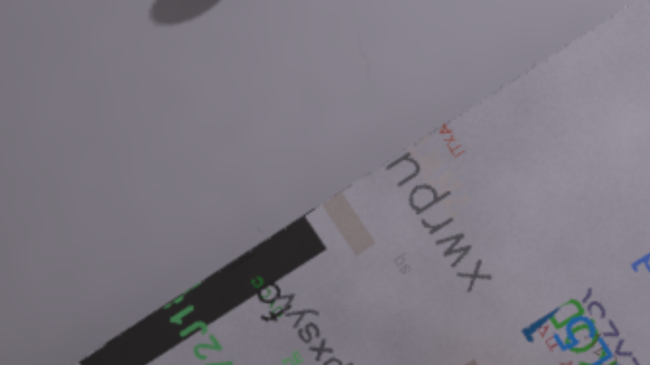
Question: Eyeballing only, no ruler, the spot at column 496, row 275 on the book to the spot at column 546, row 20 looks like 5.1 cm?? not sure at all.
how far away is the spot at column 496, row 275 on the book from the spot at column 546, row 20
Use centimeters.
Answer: My estimate is 6.9 cm.

